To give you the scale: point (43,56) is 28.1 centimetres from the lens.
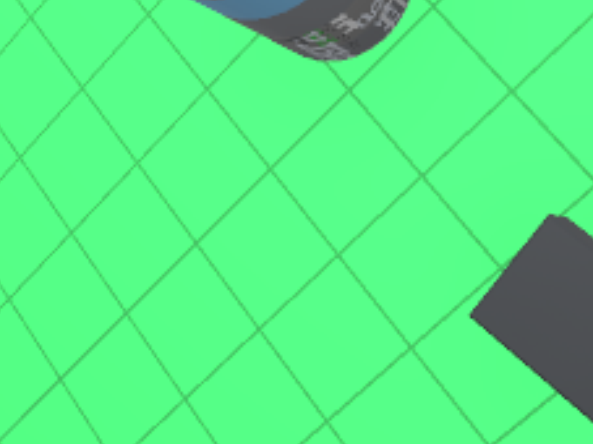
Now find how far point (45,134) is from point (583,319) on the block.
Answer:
20.8 centimetres
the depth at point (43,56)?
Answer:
28.1 centimetres
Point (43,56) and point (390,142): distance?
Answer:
14.1 centimetres
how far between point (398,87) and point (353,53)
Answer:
1.7 centimetres
